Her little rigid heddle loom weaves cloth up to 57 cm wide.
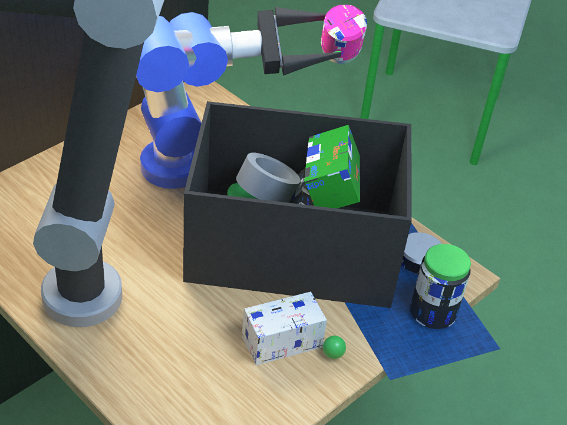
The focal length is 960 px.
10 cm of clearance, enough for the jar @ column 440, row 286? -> Yep.
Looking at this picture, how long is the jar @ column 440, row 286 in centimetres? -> 15
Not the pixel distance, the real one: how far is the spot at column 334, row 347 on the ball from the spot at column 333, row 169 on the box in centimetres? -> 30
